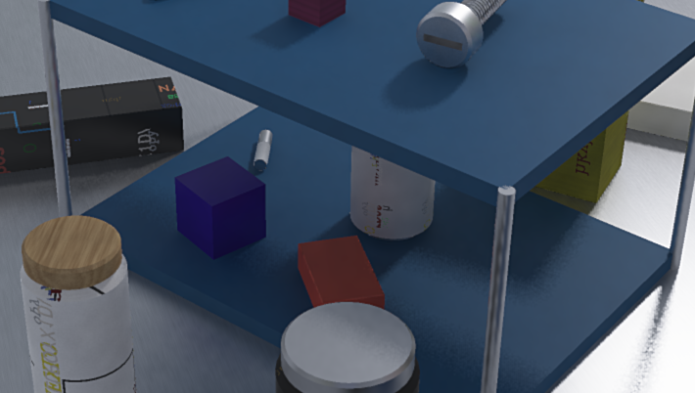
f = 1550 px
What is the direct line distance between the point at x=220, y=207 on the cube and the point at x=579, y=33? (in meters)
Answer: ~0.273 m
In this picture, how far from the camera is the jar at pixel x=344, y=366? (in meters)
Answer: ~0.814 m
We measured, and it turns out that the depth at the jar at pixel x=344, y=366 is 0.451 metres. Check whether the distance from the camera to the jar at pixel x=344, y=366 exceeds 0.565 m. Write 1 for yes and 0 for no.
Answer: 0
